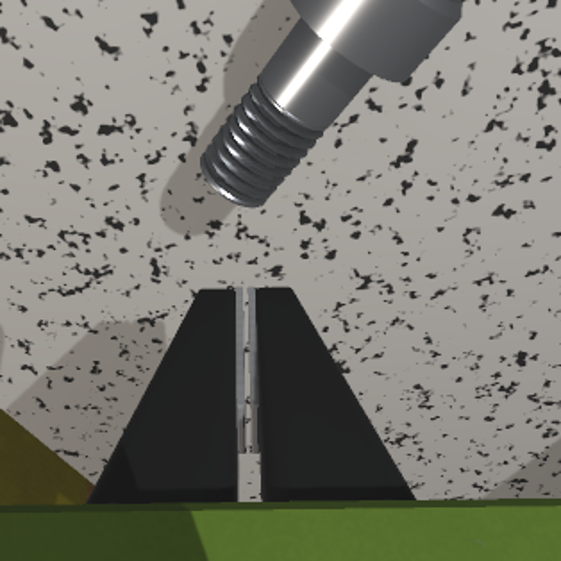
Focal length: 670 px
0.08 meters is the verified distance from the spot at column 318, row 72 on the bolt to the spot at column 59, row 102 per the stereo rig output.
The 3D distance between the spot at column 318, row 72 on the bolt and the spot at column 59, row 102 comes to 0.08 meters.
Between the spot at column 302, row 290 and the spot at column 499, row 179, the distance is 0.08 meters.
